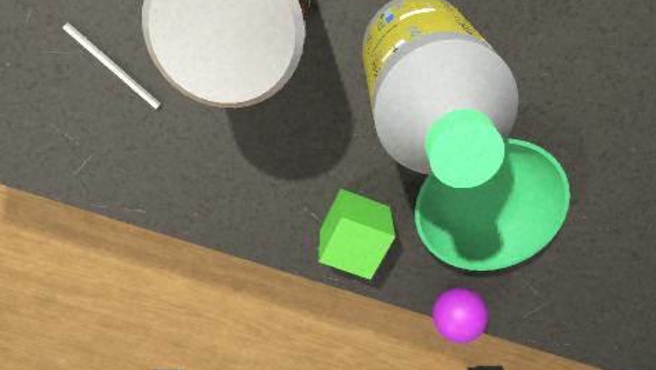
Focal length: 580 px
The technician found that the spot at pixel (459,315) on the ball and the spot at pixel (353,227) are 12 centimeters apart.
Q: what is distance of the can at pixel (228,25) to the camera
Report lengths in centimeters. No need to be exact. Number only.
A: 27
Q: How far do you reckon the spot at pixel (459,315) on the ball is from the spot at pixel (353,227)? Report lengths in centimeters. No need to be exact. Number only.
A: 12
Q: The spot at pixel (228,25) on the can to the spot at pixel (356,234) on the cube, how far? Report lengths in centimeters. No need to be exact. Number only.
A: 19
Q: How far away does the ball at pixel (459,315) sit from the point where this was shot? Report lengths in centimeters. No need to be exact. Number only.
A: 45
